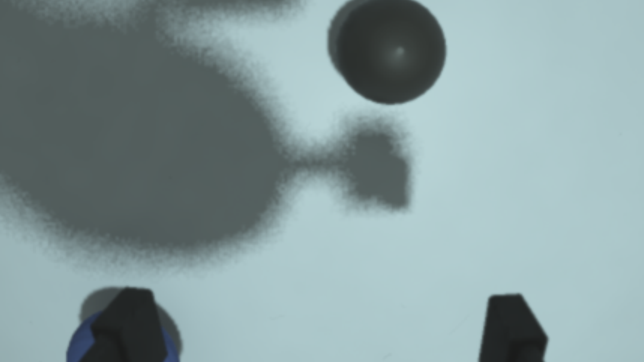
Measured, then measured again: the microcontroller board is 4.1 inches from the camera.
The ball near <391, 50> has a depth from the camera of 5.2 inches.
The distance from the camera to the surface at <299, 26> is 6.6 inches.
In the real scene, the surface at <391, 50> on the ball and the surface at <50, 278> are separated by 8 inches, point to point.
